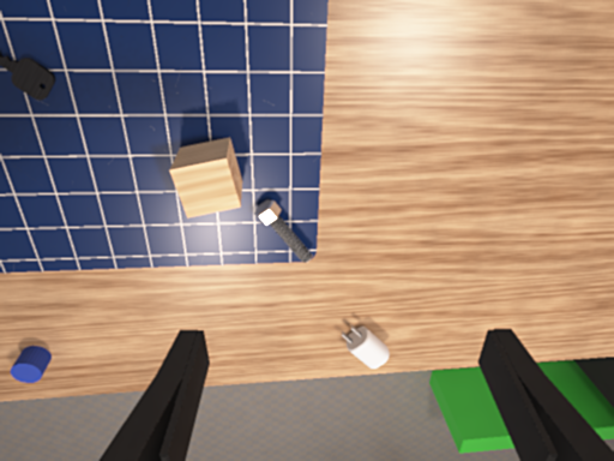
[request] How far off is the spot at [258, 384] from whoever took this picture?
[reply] 186.9 cm
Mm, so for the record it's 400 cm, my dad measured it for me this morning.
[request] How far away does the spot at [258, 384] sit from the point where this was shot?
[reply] 400 cm
